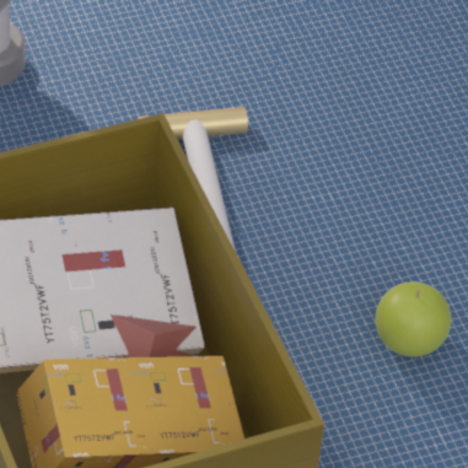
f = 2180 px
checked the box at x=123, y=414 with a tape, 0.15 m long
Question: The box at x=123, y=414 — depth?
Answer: 1.49 m

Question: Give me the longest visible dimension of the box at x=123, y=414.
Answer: 0.15 m

